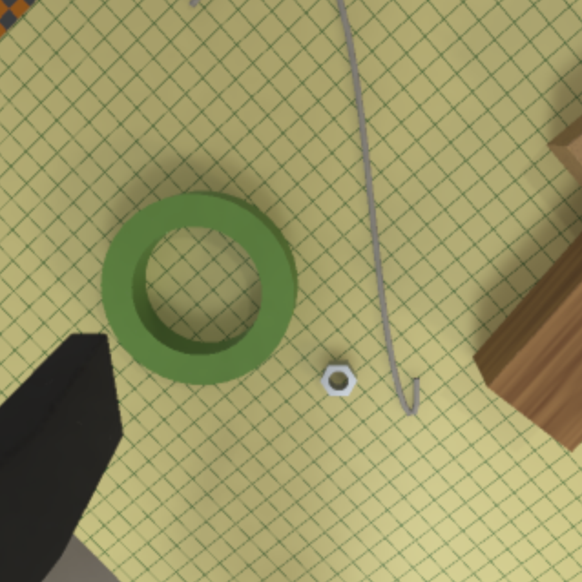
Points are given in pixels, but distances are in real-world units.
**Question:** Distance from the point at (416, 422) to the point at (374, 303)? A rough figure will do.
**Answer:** 8cm

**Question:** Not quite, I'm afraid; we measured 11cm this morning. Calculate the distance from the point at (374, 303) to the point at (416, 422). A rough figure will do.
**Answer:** 11cm

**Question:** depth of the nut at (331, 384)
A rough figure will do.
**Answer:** 55cm

